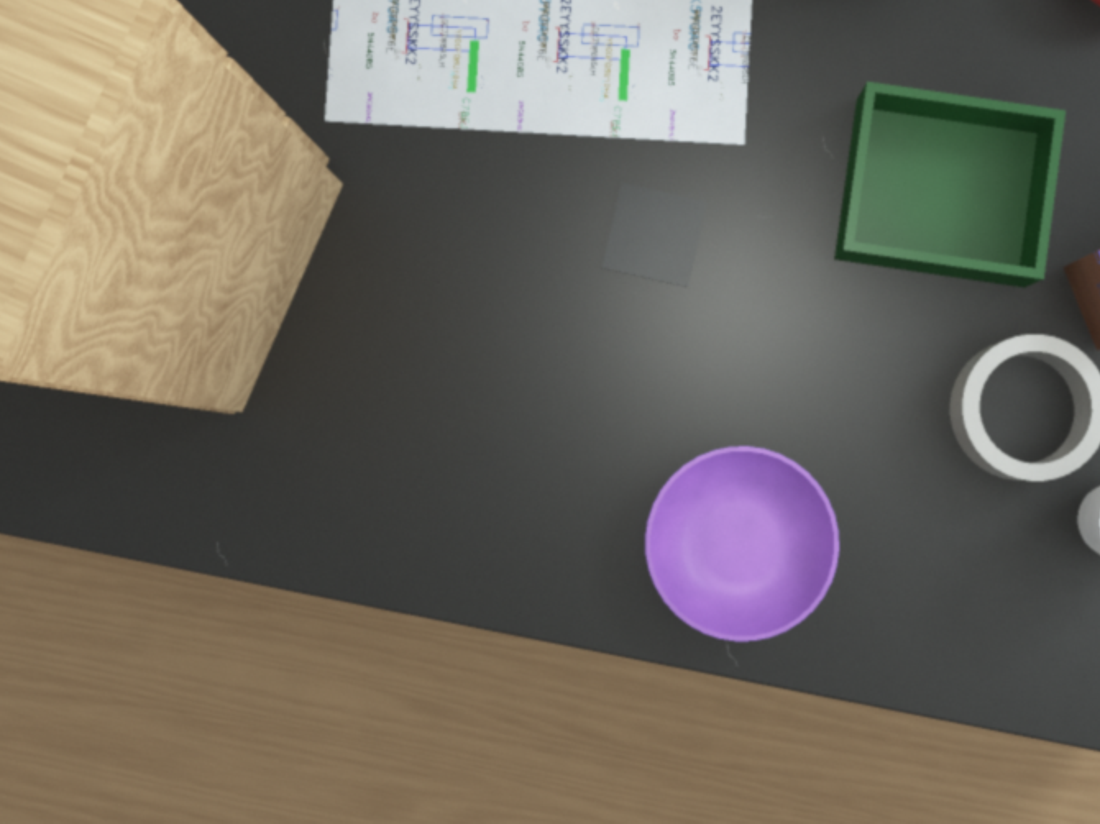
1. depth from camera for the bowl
1.23 m from the camera.
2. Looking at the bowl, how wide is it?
It measures about 0.13 m.
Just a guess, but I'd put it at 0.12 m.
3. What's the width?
Maybe 0.13 m.
